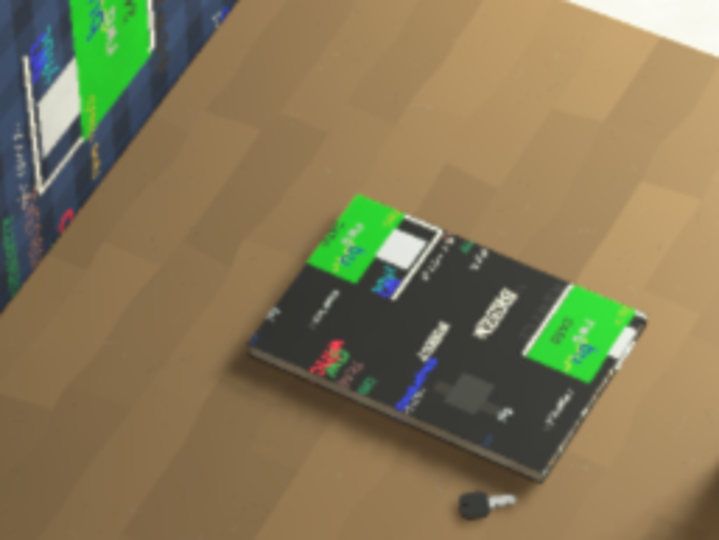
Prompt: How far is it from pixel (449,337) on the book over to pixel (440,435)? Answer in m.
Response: 0.08m

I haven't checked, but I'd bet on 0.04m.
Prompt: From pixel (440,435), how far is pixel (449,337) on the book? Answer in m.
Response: 0.08m

